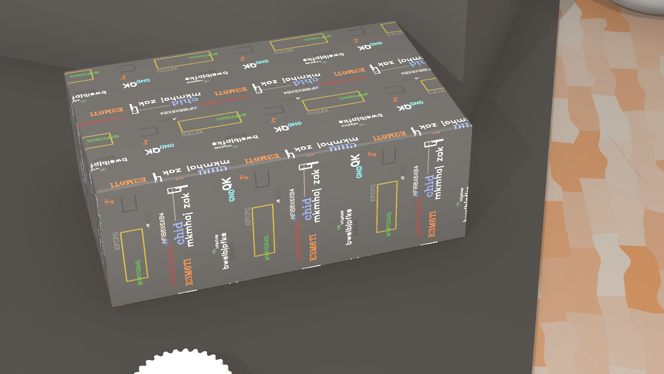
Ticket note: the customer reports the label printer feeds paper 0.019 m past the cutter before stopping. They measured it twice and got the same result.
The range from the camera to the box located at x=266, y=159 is 0.539 m.
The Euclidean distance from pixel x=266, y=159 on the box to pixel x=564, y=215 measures 0.16 m.
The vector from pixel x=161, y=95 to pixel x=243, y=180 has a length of 0.069 m.
